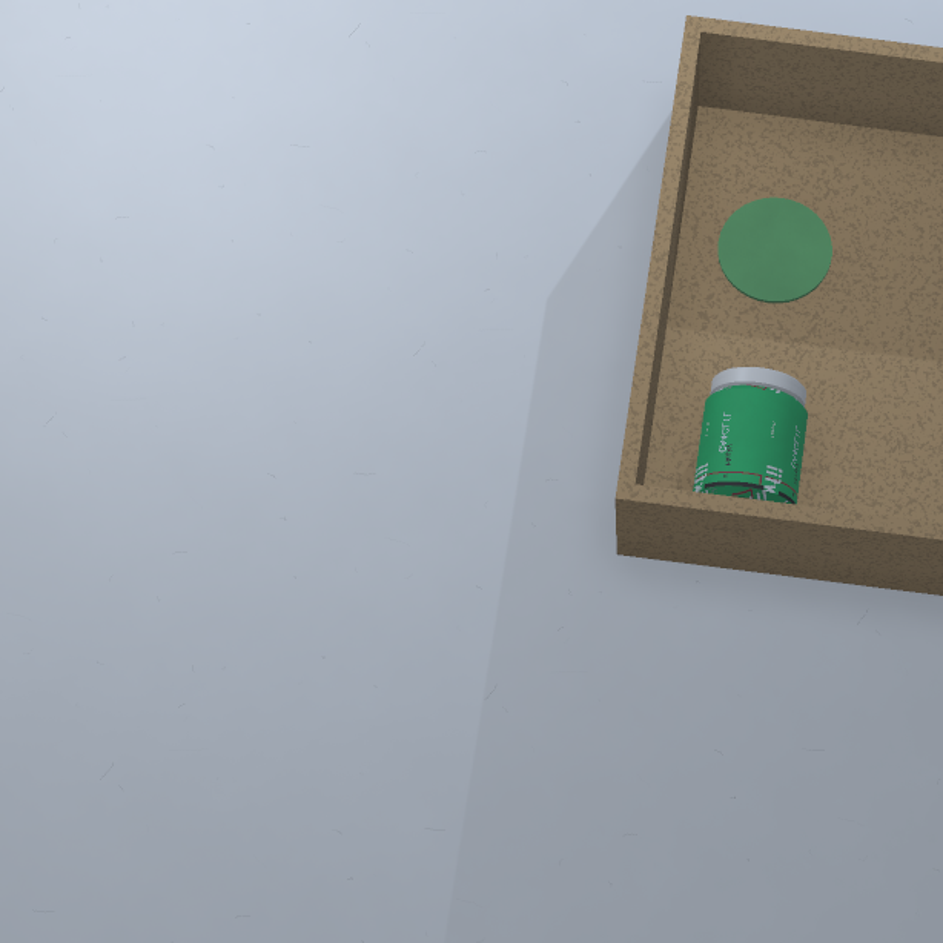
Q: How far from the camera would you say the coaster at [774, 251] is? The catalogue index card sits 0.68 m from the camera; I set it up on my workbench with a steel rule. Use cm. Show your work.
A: Real span: about 9.0 cm
Edges: (718, 251), (831, 251)
Apparent span = 831 - 718 = 113 px
Focal length: about 2890 px
Distance from the camera = focal length * real span / apparent span = 2890 * 9.0 / 113 = 230.2 cm
